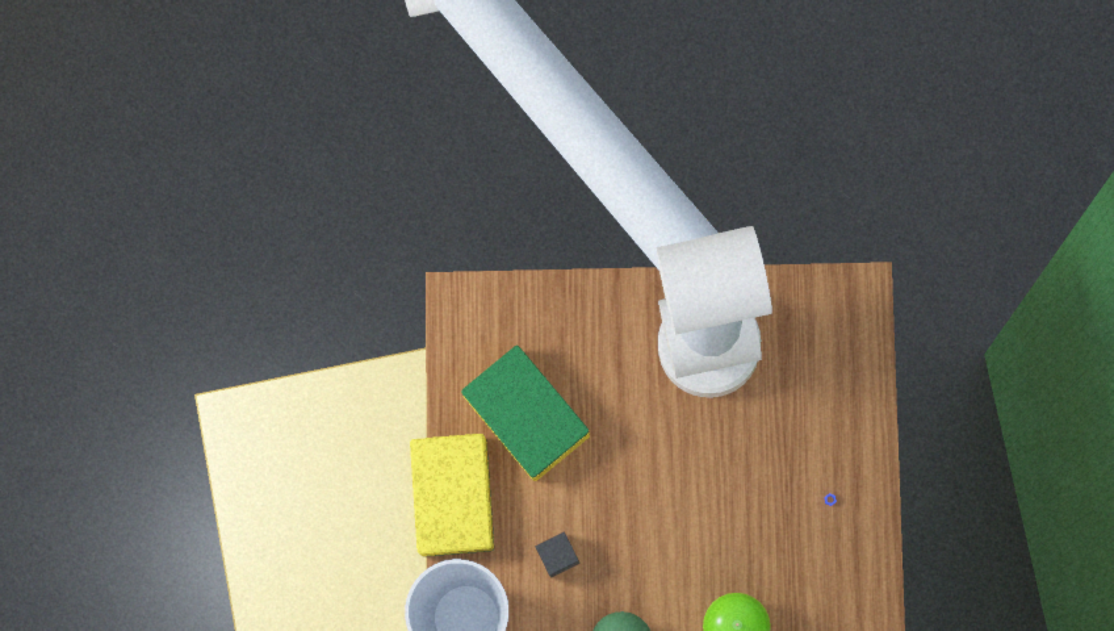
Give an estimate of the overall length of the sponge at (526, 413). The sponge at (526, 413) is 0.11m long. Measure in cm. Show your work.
True size = 11.0 cm (as stated)
Answer: 11.0 cm
